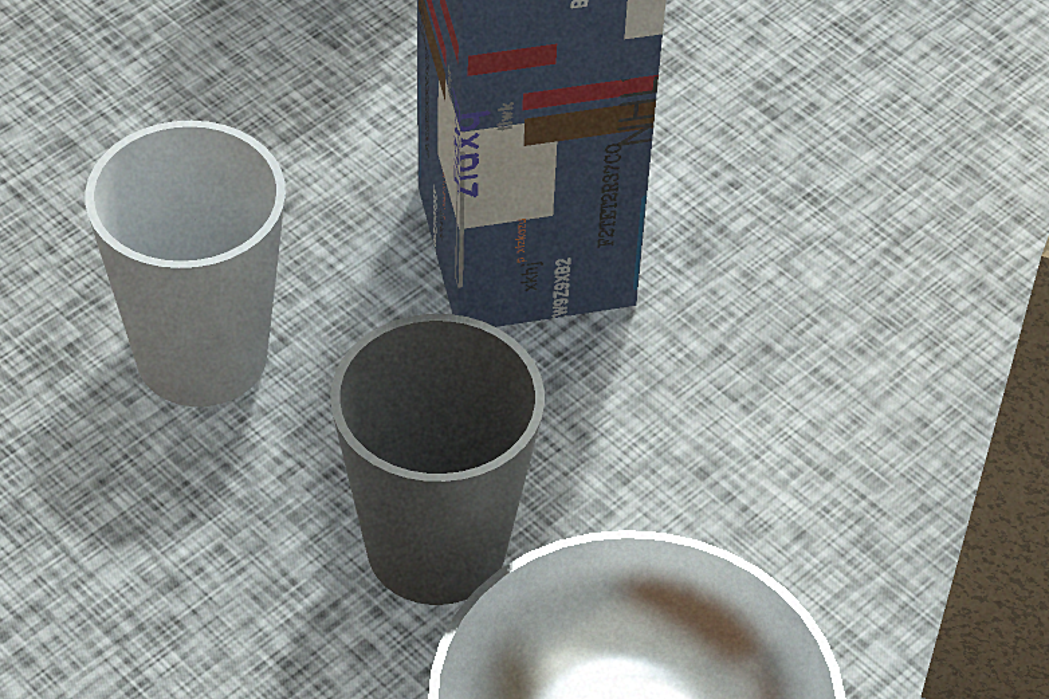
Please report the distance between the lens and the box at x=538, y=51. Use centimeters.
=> ~88.7 cm.
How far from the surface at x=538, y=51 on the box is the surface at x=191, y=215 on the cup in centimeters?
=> ~15 cm.
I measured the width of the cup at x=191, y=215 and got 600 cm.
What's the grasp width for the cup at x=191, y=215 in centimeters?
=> I think there's been a mix-up: it looks like 5.8 cm, not 600 cm.
